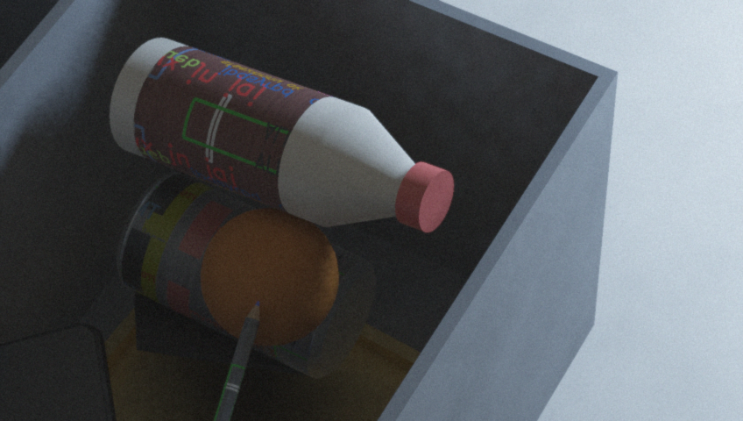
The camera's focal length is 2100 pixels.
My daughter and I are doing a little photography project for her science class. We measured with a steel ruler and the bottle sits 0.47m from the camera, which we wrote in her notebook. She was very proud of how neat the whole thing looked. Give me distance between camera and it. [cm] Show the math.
Depth = 47.0 cm (as stated)
There's nothing to calculate: the depth is 47.0 cm.
